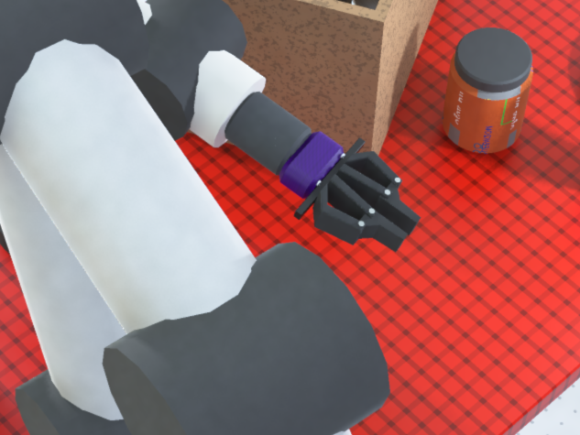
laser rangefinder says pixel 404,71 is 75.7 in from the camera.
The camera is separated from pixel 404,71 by 75.7 in.
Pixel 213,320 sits 41.1 in from the camera.
